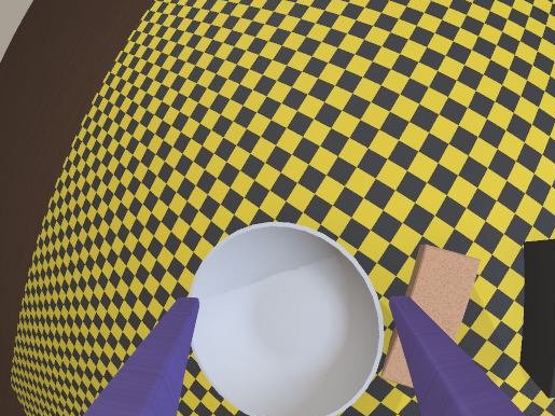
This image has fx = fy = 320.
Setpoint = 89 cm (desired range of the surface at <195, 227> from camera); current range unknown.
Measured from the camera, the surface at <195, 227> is 29 cm away.
